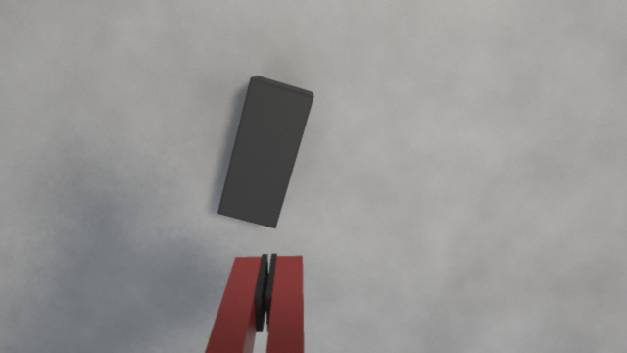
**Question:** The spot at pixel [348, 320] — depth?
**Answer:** 286 millimetres

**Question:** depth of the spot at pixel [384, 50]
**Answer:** 234 millimetres

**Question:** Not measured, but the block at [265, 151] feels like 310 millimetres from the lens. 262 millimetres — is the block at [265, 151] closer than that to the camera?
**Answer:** yes

